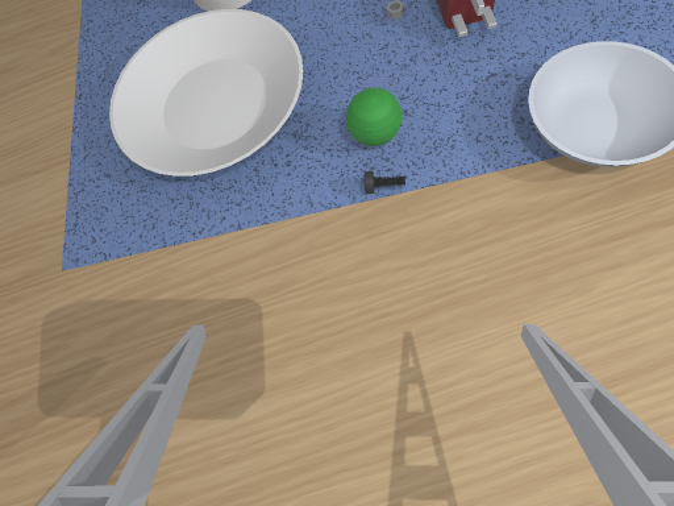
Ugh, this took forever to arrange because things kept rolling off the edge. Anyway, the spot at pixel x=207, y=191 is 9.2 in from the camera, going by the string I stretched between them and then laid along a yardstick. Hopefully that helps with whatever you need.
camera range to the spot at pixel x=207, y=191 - 9.2 in.
